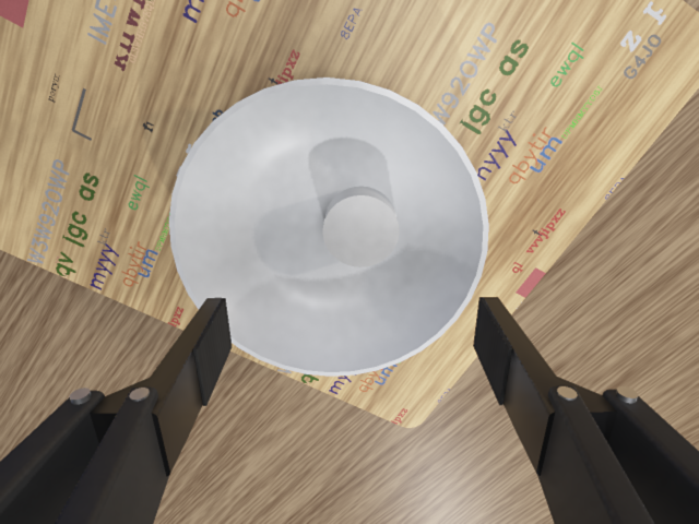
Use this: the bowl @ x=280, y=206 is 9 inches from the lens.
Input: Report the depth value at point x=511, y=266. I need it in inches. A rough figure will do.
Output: 10 inches
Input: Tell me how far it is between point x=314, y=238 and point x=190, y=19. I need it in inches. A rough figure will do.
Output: 5 inches
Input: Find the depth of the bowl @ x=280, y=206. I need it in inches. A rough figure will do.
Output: 9 inches
